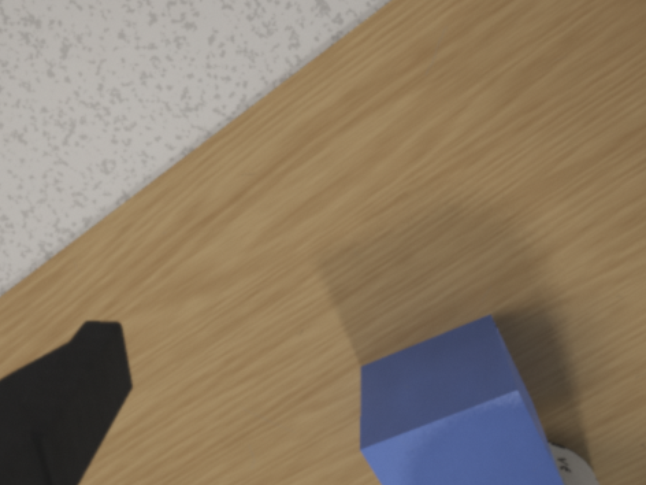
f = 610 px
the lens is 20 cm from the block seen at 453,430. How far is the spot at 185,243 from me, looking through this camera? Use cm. 22.8
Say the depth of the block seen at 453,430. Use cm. 20
